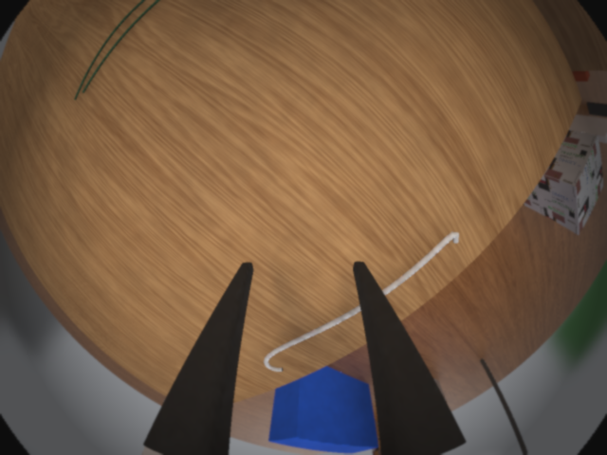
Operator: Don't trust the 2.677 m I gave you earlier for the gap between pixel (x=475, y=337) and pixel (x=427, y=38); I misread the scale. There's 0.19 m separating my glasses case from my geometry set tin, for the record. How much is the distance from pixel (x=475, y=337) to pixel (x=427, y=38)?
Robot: approx. 2.135 m
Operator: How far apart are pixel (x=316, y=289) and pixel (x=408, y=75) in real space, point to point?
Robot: approx. 0.19 m
